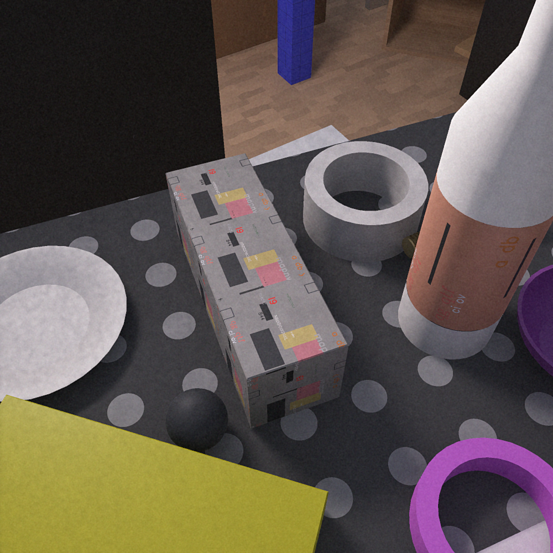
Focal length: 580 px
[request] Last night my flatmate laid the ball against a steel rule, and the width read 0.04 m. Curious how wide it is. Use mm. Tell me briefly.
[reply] 40 millimetres wide.
